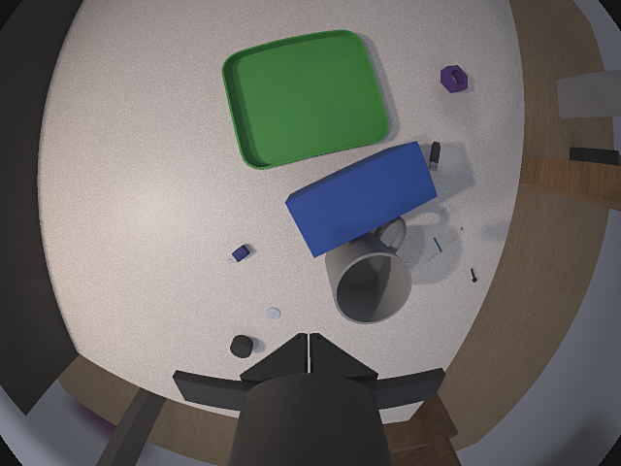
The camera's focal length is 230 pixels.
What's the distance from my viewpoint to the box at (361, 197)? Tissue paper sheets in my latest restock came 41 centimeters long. 20.7 centimeters.
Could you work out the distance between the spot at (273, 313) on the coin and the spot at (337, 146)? 25.3 centimeters.
